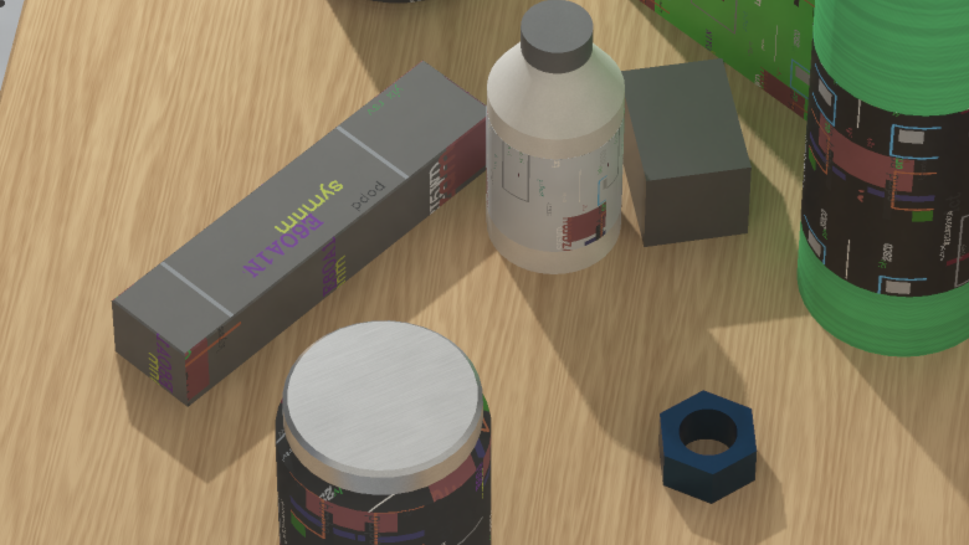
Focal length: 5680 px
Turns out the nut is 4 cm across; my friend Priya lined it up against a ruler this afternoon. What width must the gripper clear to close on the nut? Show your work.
True span ~ 4.0 cm (as stated)
Answer: 4.0 cm
